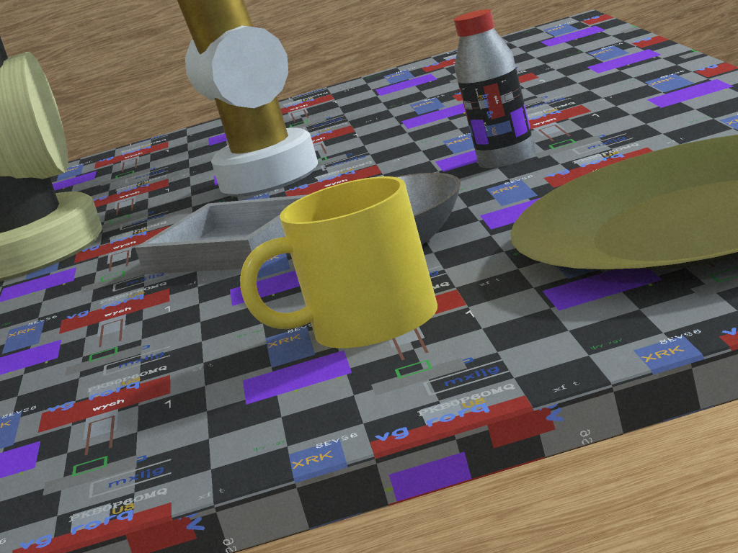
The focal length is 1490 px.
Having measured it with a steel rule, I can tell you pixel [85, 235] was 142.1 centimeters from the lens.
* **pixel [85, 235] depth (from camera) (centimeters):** 142.1
